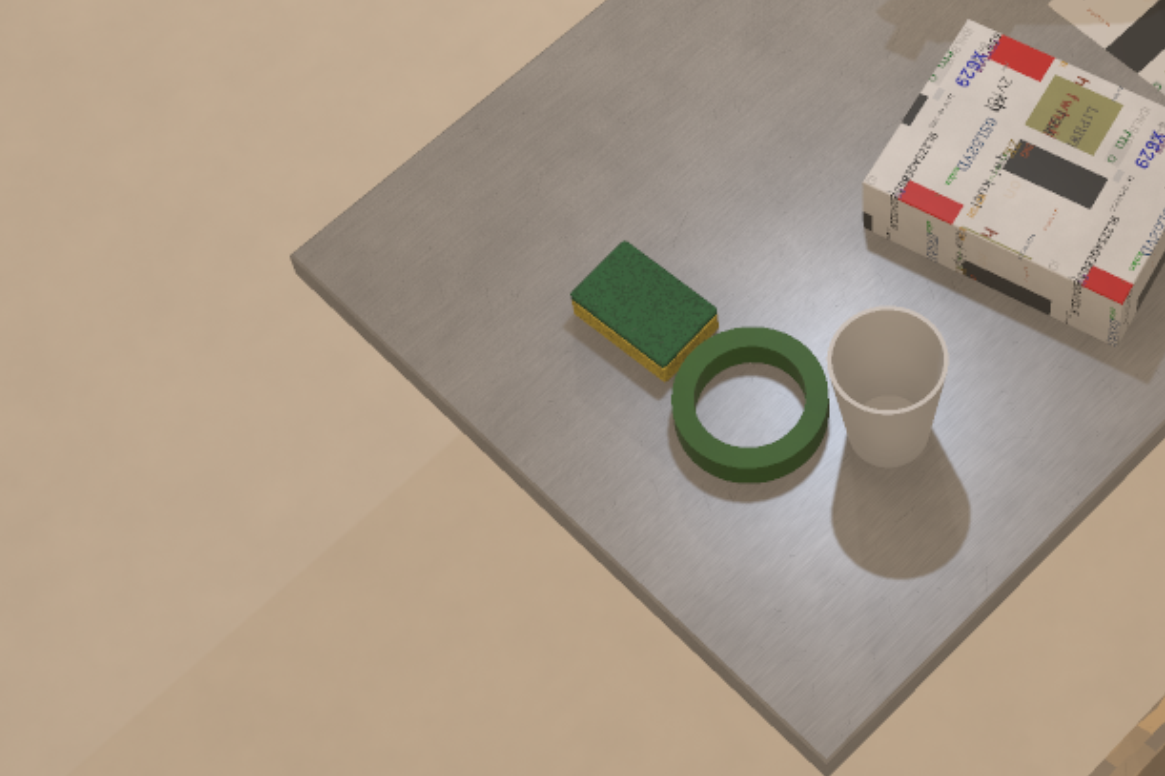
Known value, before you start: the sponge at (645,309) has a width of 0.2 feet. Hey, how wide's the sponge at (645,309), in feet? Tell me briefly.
Edge to edge, the sponge at (645,309) spans 0.2 feet.

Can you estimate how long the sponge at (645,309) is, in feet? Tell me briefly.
The span of the sponge at (645,309) along its longest direction is 0.3 feet.

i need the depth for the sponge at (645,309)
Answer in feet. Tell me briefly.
The camera sees the sponge at (645,309) at a depth of 6.2 feet.

